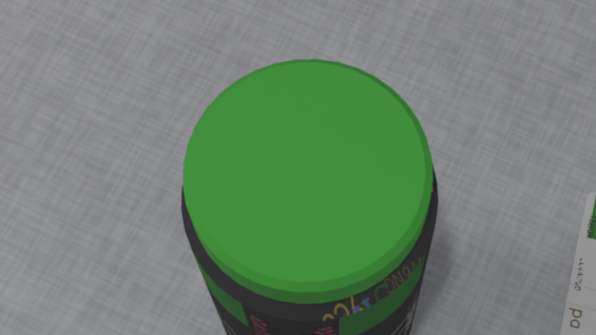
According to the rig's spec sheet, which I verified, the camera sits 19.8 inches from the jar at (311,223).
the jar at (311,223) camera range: 19.8 inches
